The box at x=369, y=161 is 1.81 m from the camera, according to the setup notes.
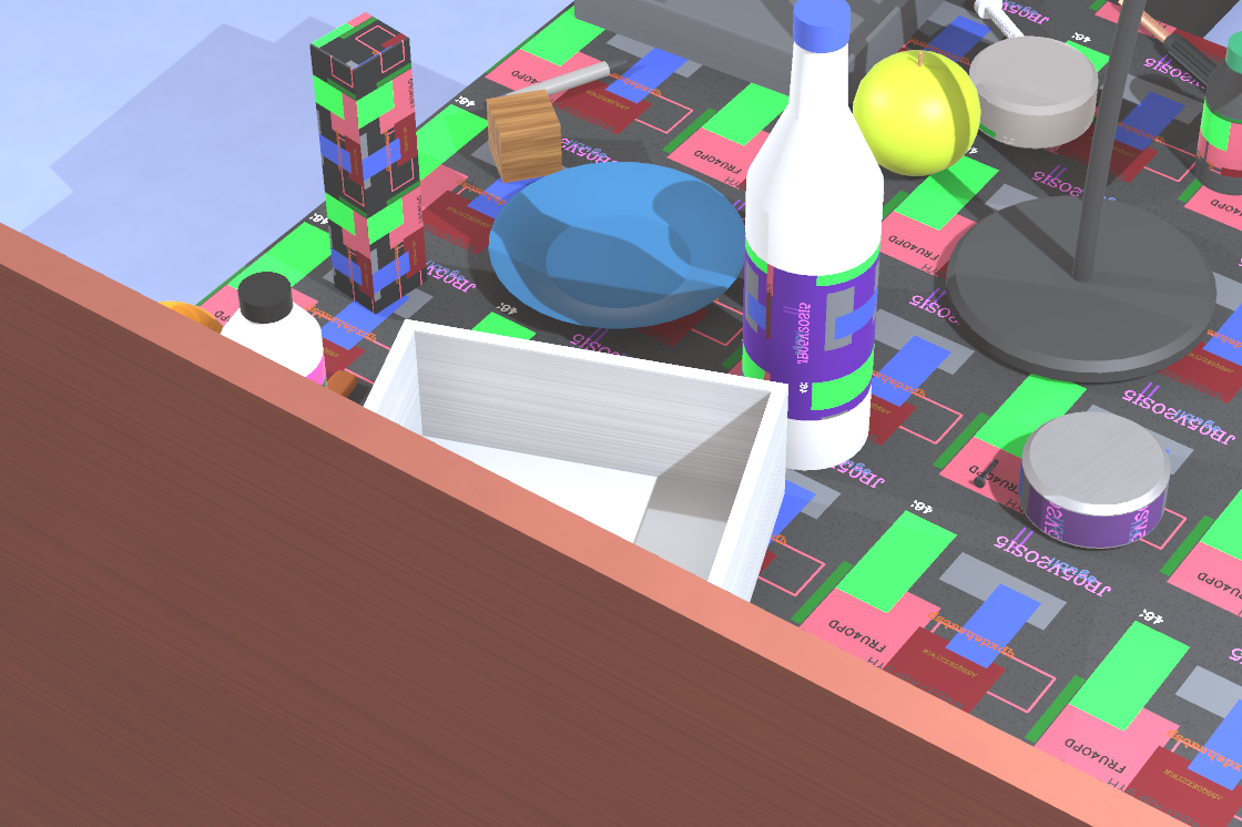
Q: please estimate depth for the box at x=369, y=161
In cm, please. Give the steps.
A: Distance from the camera = 181.0 cm (from the question)
There's nothing to calculate: the depth is 181.0 cm.
